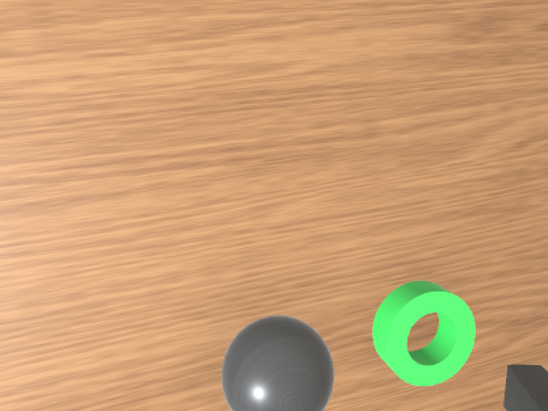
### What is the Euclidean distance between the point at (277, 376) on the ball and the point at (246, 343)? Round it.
about 2 centimeters

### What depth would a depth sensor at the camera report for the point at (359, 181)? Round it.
about 28 centimeters

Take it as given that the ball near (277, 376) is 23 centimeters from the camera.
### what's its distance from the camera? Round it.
23 centimeters

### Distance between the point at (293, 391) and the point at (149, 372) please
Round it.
about 9 centimeters

